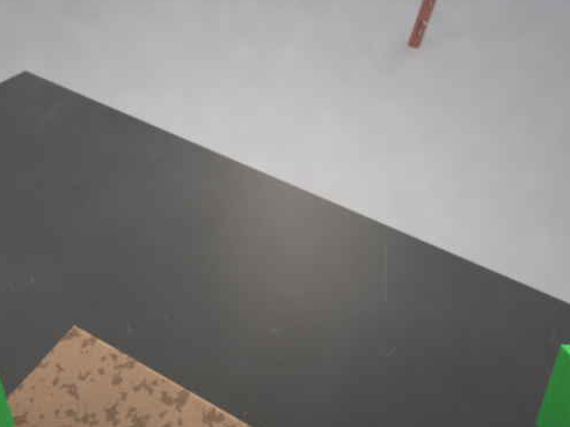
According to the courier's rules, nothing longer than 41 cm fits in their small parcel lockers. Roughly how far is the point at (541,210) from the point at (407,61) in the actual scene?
Just about 110.3 cm.
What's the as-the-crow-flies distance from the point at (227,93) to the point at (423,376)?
Just about 183.6 cm.
